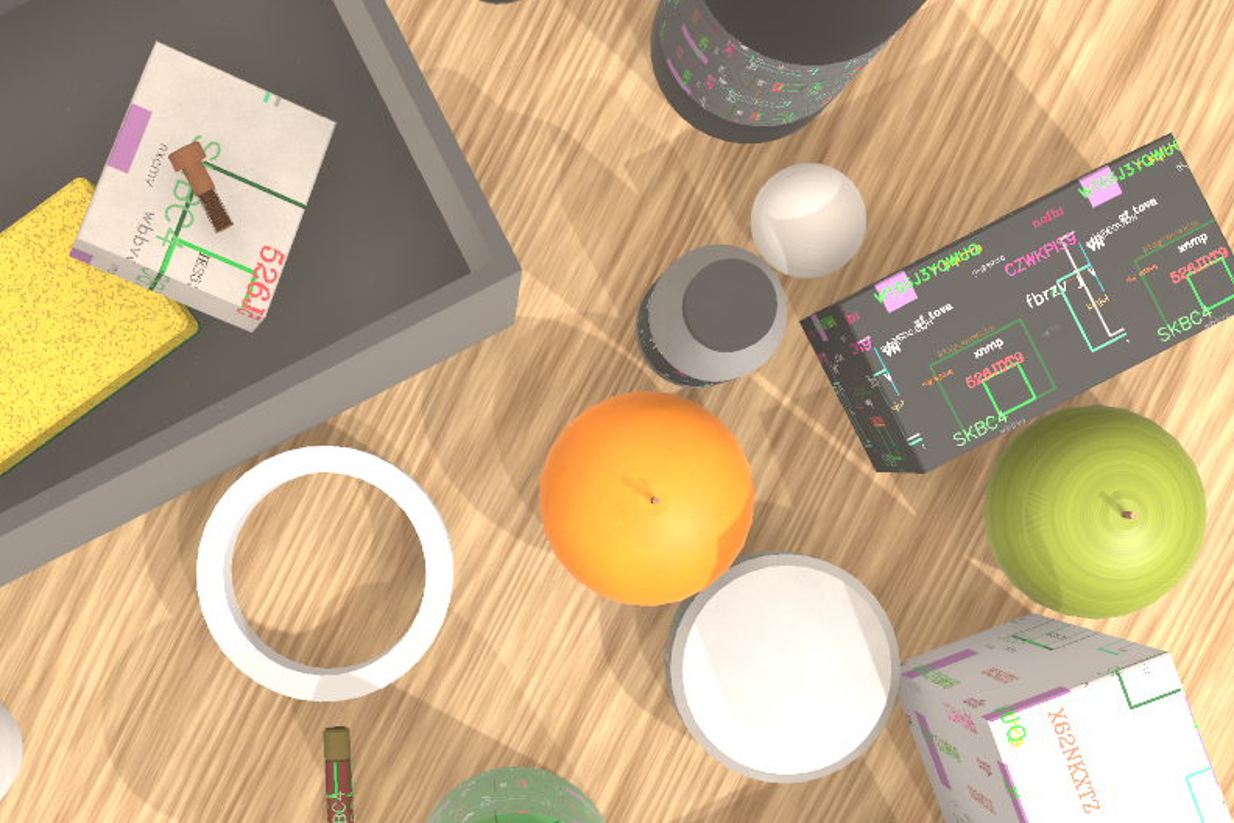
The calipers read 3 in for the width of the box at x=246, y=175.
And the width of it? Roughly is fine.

3 in.

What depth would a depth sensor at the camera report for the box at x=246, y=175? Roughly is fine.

30 in.

